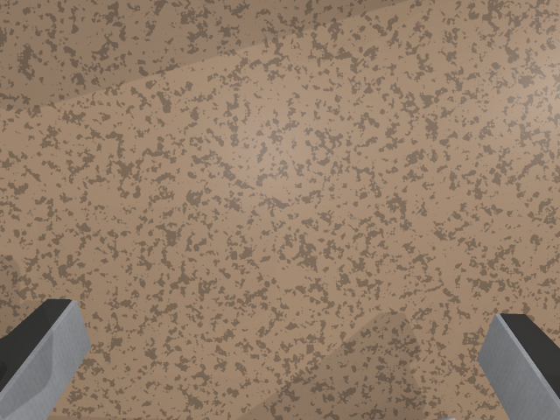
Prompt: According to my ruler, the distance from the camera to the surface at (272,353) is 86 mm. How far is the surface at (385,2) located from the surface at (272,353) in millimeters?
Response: 86 mm

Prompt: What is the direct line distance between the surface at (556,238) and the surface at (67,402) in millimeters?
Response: 123 mm

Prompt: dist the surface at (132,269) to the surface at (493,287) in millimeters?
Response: 86 mm

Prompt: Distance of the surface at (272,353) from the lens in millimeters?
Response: 86 mm

